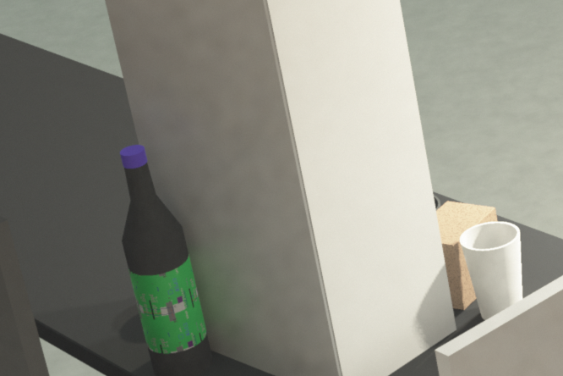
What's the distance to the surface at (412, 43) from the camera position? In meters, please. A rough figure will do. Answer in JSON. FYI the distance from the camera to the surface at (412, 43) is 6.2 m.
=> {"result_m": 6.2}
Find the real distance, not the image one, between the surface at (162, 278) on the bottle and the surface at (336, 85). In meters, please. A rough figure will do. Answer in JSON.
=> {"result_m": 0.4}
